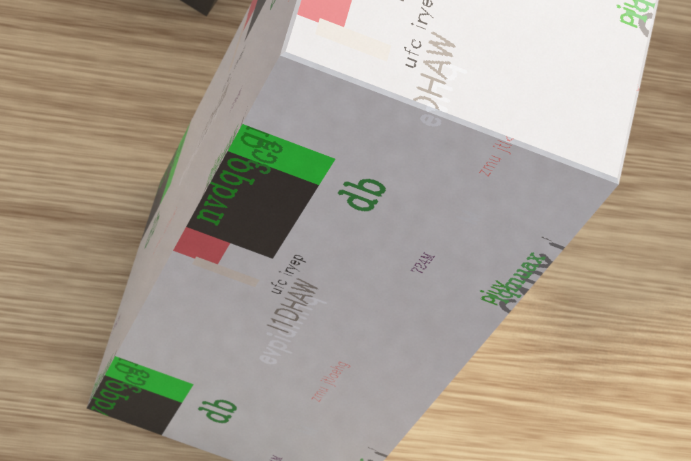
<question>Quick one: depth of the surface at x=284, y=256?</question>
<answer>Approximately 0.577 m</answer>
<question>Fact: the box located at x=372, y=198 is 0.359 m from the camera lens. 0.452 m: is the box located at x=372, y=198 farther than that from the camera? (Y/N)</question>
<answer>N</answer>
